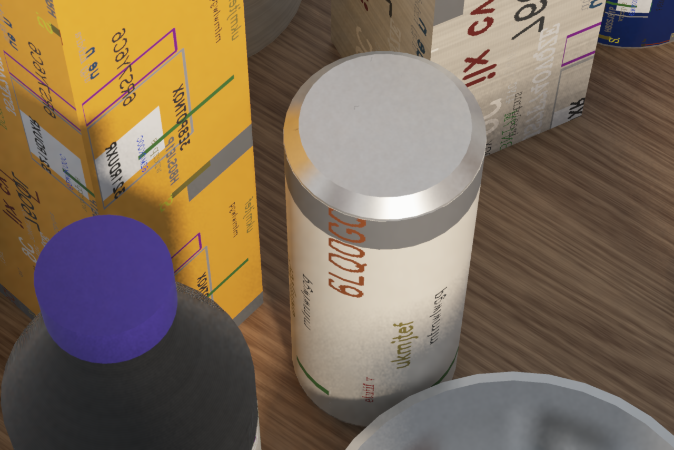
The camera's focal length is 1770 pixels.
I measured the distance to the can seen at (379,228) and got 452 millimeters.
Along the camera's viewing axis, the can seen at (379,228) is 452 millimeters out.
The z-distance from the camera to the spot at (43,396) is 405 millimeters.
